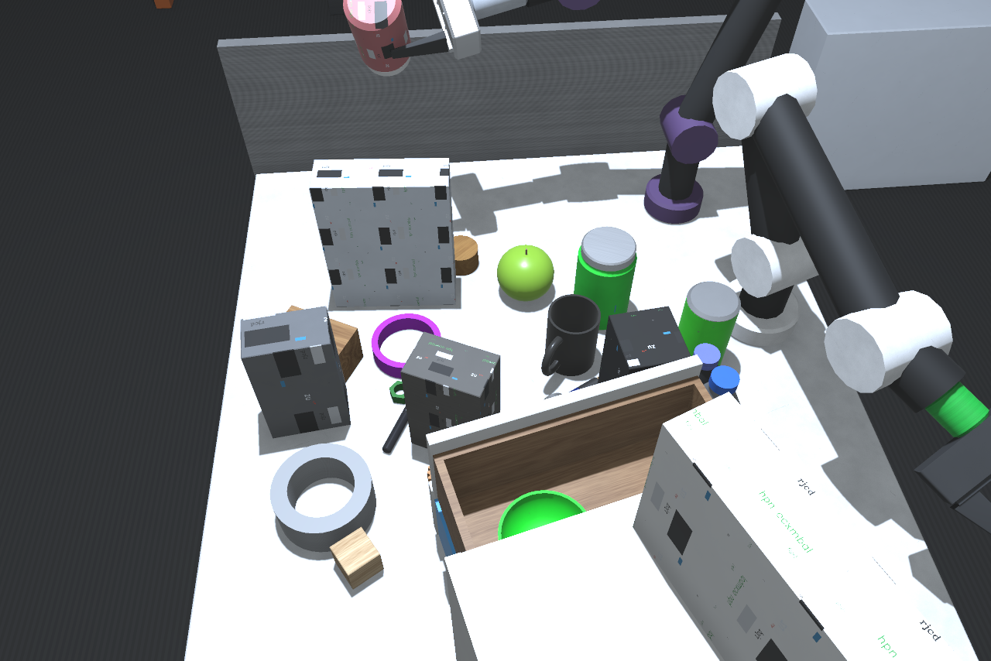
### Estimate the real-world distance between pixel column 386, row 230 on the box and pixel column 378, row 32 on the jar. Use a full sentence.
The Euclidean distance from pixel column 386, row 230 on the box to pixel column 378, row 32 on the jar measures 23.7 cm.

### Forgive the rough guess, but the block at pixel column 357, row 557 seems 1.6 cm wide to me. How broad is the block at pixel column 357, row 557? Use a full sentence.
For the block at pixel column 357, row 557, the width is 4.2 cm.

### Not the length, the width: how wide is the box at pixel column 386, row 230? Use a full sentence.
The span of the box at pixel column 386, row 230 from edge to edge is 17.1 cm.

